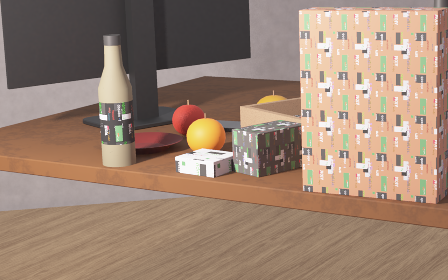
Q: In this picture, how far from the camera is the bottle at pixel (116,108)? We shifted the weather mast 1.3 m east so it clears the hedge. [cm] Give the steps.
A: Real size: about 23.4 cm
Edges: (111, 34), (119, 166)
Size in pixels = sqrt((119 - 111)^2 + (166 - 34)^2) = 132 px
Focal length: about 1010 px
Distance from the camera = focal length * real size / size in pixels = 1010 * 23.4 / 132 = 179.0 cm
